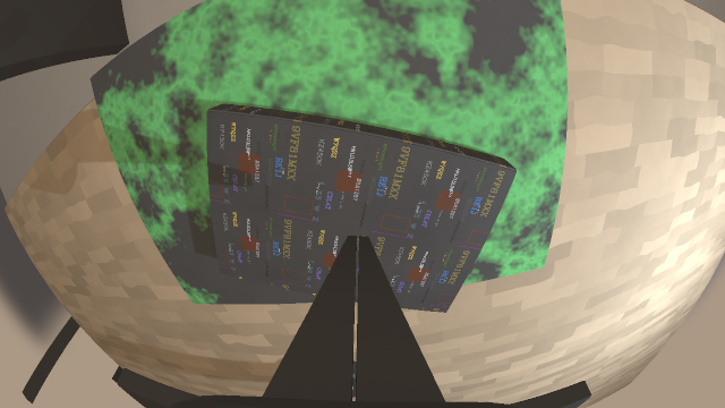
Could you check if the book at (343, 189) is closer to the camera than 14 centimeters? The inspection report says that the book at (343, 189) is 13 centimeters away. Yes.
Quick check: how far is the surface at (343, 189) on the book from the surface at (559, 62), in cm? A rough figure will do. Around 13 centimeters.
